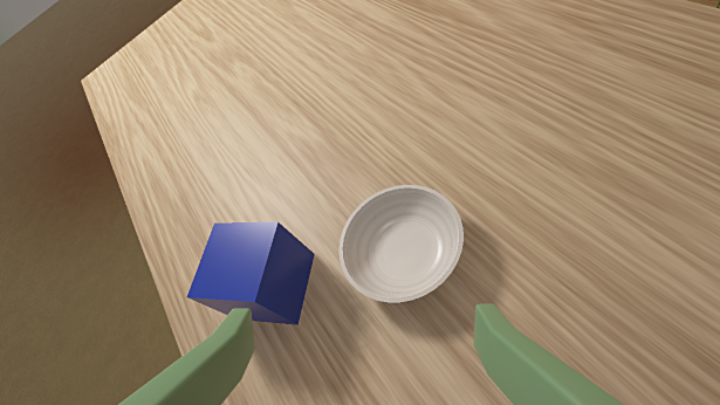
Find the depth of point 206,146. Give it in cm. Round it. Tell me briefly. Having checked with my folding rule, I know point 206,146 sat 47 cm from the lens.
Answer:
From what you told me, 47 cm.
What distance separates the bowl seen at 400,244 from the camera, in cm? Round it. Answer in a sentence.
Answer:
The camera is 31 cm from the bowl seen at 400,244.
